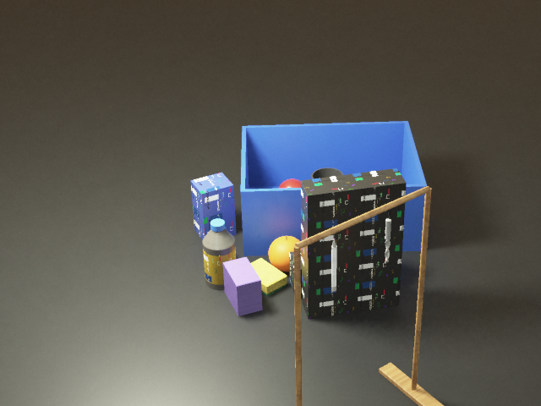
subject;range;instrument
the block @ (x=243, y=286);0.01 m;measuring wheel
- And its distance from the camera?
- It looks closer to 1.91 m, so I'd double-check that 0.01 m.
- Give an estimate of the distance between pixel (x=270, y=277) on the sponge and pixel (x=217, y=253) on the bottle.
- About 0.13 m.
